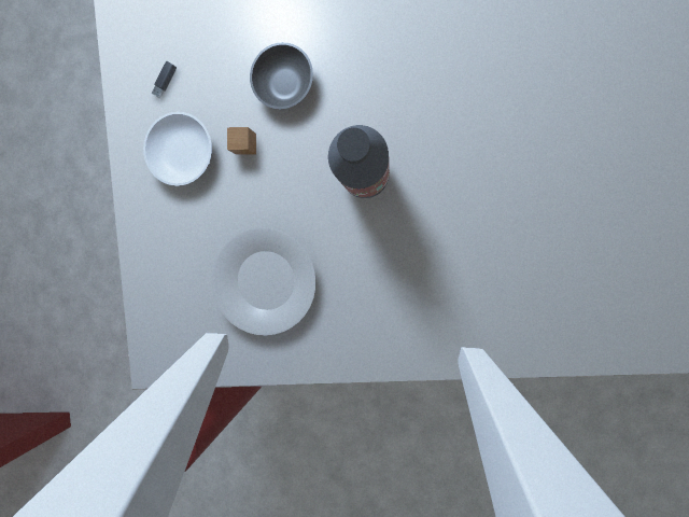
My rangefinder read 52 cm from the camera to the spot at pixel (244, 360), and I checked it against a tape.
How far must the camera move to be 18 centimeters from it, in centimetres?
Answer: 34 centimeters.
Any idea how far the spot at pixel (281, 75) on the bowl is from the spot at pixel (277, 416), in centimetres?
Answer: 112.2 centimeters.
